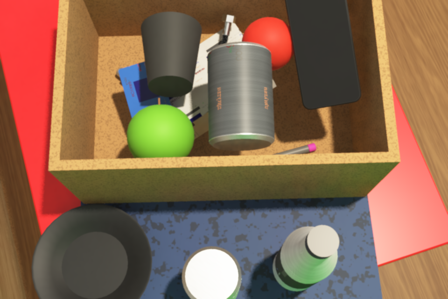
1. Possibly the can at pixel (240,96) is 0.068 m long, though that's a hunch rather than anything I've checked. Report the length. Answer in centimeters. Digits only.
12.3
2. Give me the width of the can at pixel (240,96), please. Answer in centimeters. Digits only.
7.2
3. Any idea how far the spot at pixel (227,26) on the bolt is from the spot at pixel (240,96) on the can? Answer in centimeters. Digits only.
16.7
